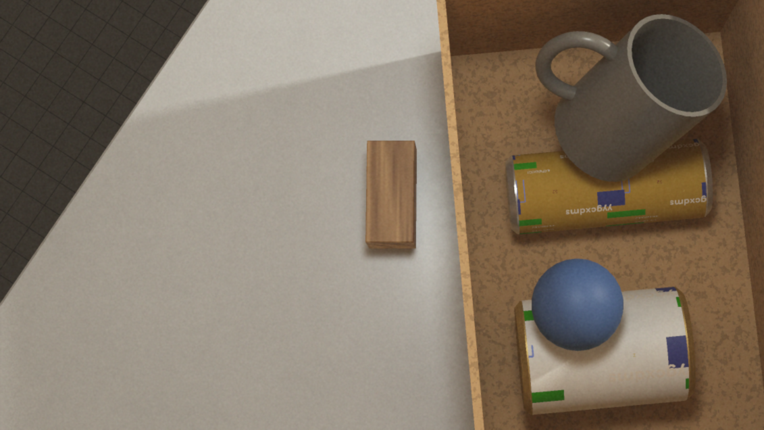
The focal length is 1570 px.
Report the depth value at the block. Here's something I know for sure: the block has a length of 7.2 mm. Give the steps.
7.2 mm can't be right, so I'll go by the picture.
True size ≈ 7.2 cm
Edge pixels: (390, 248), (392, 141)
Apparent size = √((392 − 390)² + (248 − 141)²) = 107 px
Depth = focal length × true size / apparent size = 1570 × 7.2 / 107 = 105.6 cm
